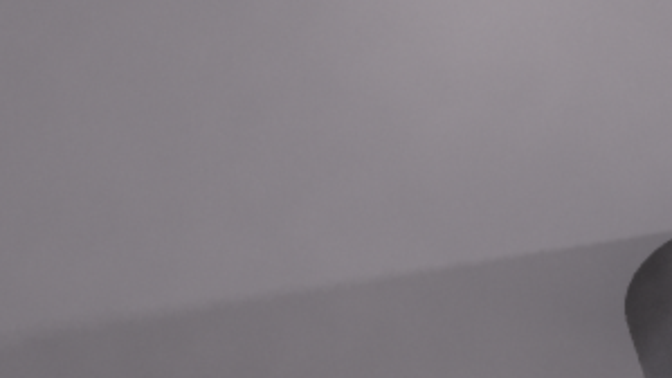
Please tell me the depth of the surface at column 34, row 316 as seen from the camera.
10.7 inches

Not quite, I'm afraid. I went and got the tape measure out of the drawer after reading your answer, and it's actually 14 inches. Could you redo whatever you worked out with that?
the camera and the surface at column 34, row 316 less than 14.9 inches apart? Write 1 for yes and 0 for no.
1

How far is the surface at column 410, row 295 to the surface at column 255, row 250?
2.7 inches

